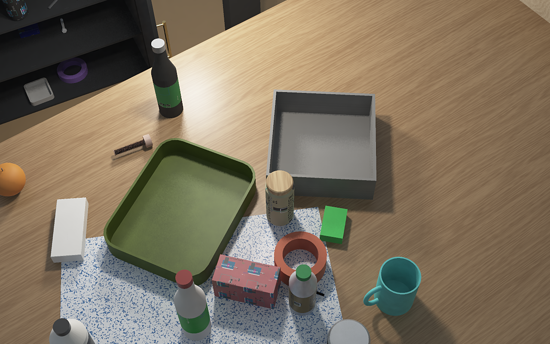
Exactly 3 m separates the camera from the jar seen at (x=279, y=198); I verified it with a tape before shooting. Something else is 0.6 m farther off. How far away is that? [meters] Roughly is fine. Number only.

3.6

